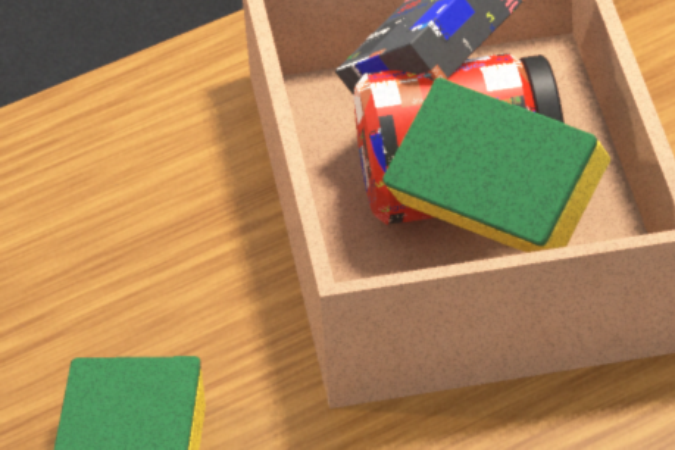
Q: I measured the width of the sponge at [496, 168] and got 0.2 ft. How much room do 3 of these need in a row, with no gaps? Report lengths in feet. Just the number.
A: 0.6
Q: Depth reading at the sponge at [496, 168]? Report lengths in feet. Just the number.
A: 5.3
